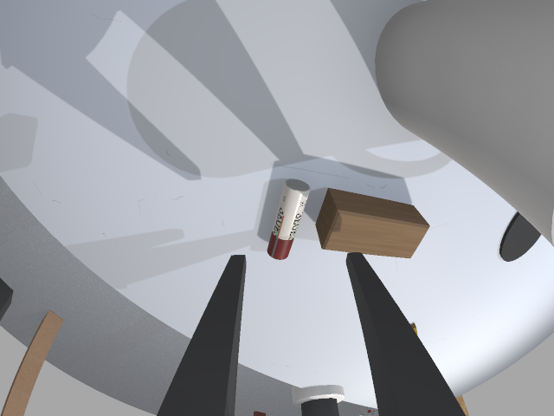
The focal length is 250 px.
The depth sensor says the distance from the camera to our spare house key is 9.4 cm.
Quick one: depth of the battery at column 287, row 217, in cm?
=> Approximately 14 cm
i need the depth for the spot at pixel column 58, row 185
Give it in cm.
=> Approximately 13.6 cm
